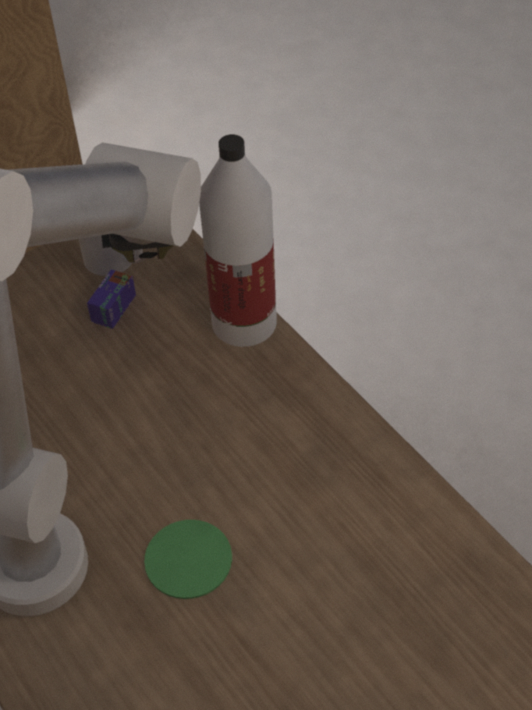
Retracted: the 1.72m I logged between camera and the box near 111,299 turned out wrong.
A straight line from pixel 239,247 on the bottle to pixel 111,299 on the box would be 0.24m long.
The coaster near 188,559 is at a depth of 1.27m.
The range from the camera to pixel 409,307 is 2.35m.
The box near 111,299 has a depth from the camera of 1.48m.
